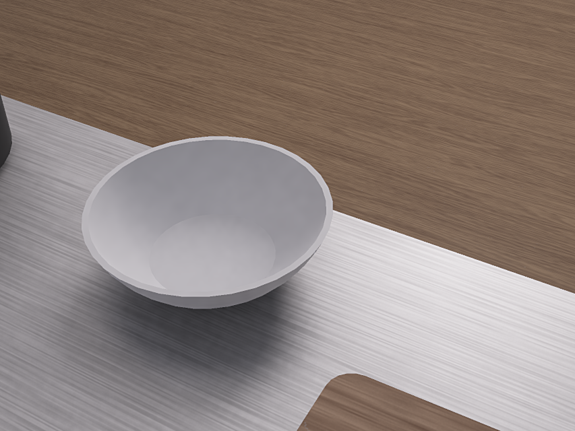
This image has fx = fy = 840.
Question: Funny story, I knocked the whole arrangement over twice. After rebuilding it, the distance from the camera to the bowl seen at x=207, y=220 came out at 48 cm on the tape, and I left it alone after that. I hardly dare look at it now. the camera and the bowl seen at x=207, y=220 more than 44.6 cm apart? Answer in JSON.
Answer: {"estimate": true}

